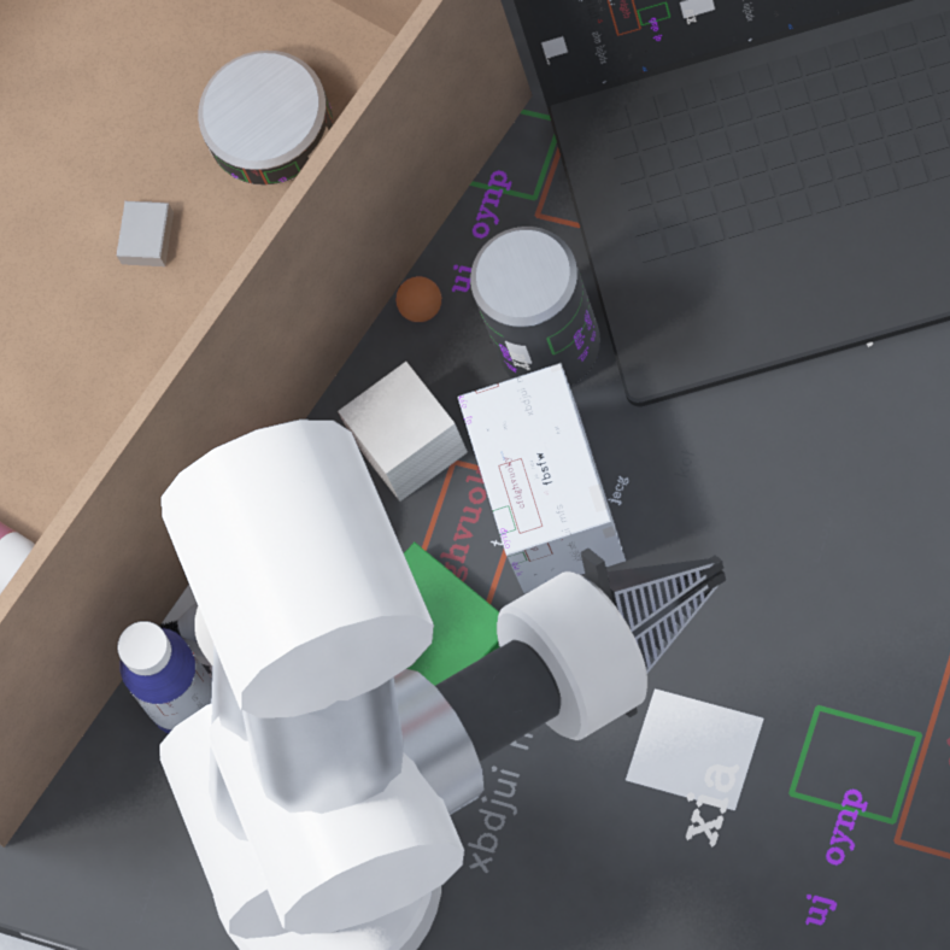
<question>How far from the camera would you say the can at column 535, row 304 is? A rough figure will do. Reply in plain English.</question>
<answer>It's 2.6 m away.</answer>
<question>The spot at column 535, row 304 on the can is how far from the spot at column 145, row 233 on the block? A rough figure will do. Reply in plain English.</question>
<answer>I get 0.3 m.</answer>
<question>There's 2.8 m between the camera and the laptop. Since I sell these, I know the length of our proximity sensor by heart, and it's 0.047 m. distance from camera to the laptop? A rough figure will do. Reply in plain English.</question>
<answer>It's 2.8 m away.</answer>
